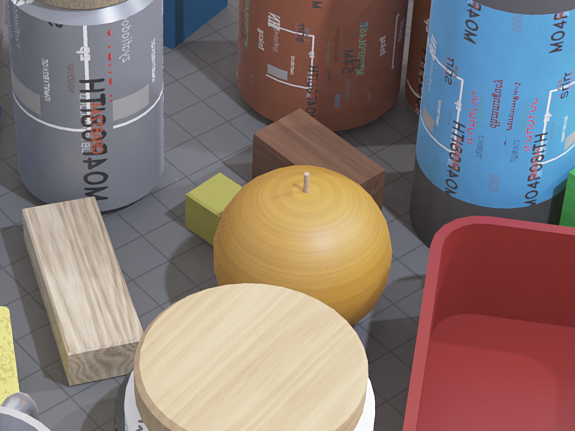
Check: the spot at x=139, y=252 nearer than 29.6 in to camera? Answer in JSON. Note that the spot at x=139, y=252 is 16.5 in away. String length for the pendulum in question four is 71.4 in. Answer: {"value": true}
